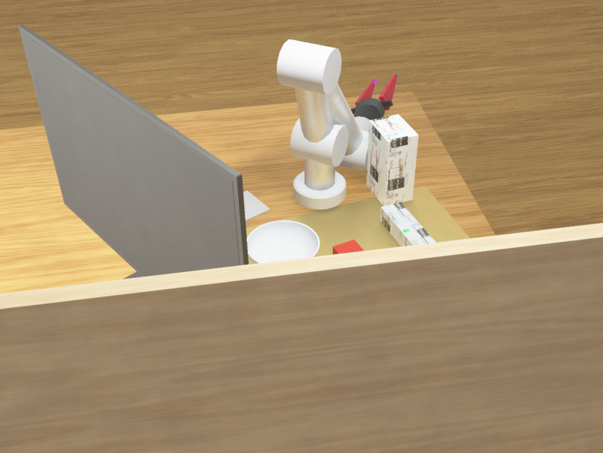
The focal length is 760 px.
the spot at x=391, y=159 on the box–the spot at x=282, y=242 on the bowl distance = 27.1 cm
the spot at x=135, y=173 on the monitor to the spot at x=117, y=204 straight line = 13.6 cm
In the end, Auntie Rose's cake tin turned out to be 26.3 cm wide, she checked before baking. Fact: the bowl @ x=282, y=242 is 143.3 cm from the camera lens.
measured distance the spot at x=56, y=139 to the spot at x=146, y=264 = 28.1 cm
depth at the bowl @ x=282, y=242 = 143.3 cm
